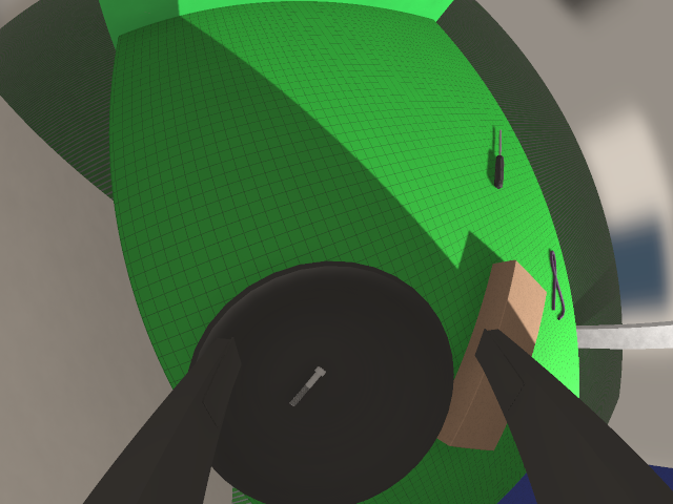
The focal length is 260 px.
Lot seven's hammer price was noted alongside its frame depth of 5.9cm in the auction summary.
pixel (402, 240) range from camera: 23.5cm
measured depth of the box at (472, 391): 19.9cm
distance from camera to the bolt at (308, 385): 17.9cm
